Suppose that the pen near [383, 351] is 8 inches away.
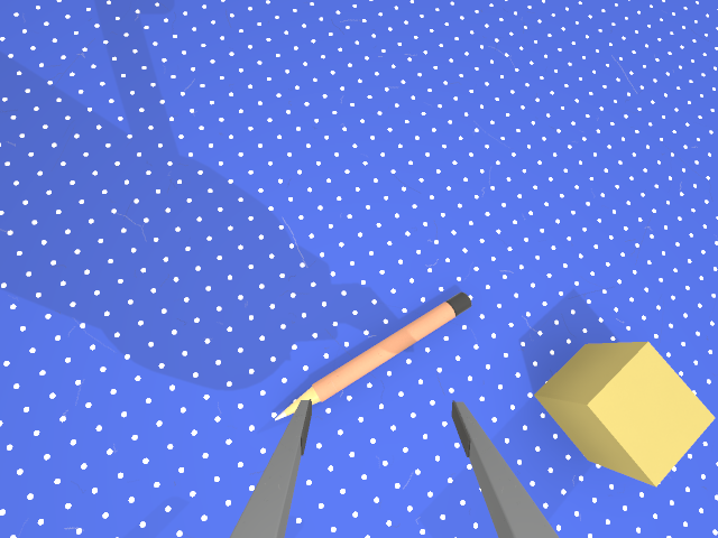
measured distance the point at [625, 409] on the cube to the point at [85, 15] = 14 inches
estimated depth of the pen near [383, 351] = 8 inches
